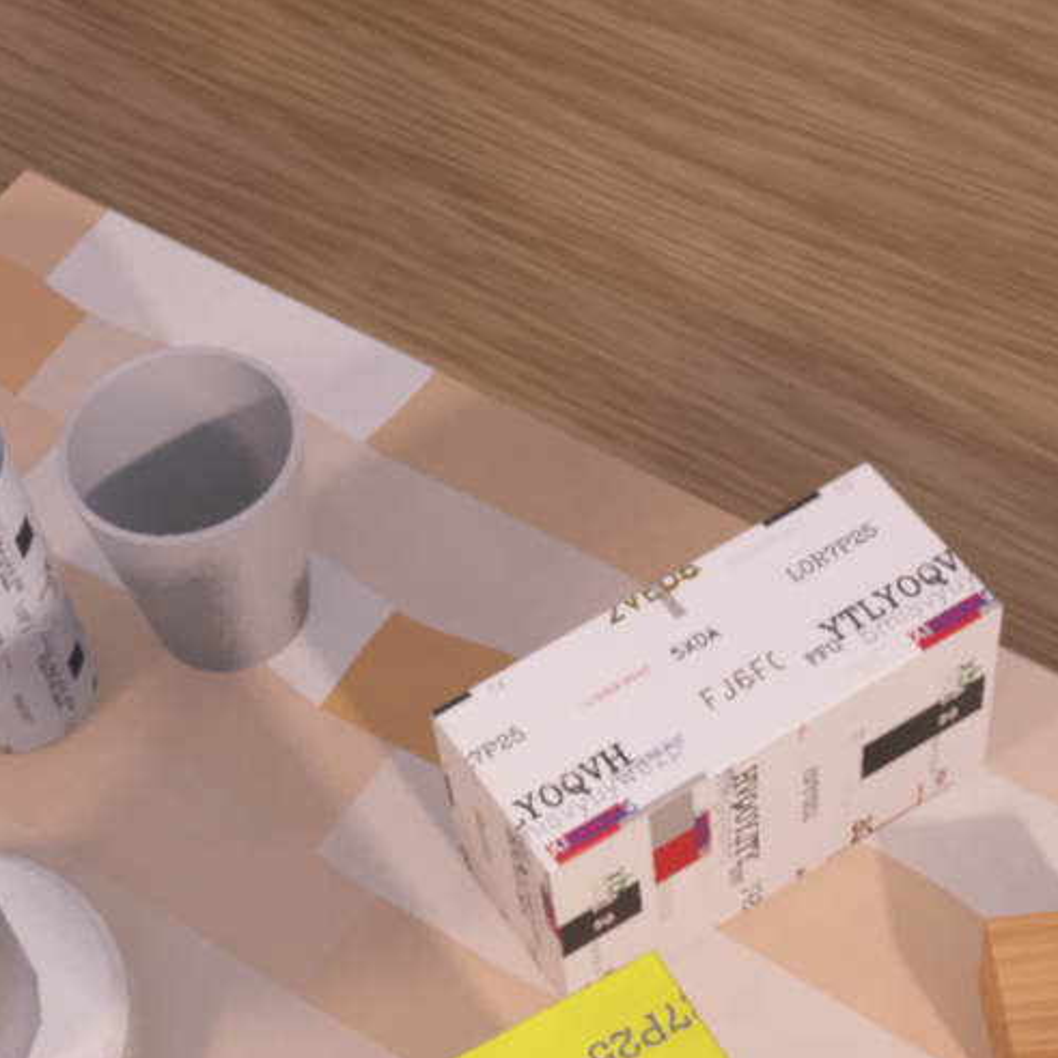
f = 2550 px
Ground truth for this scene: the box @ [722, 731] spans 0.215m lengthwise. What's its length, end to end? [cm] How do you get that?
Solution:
True span = 21.5 cm (as stated)
No estimate is needed, so the answer is 21.5 cm.
